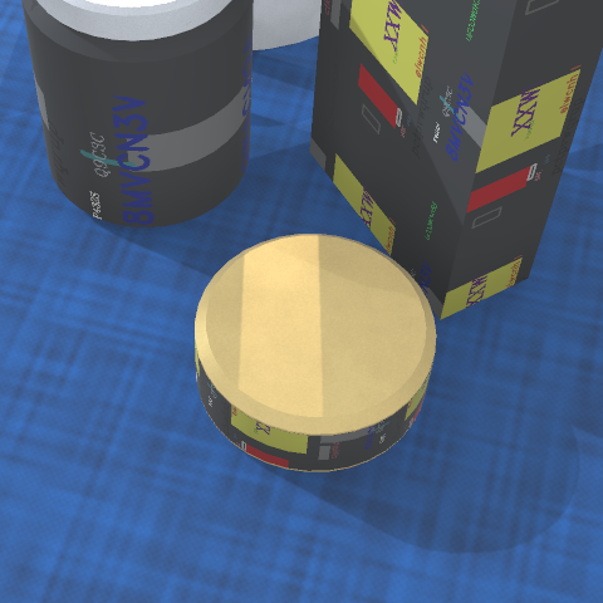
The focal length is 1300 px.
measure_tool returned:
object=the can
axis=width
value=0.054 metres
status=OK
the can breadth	0.054 metres
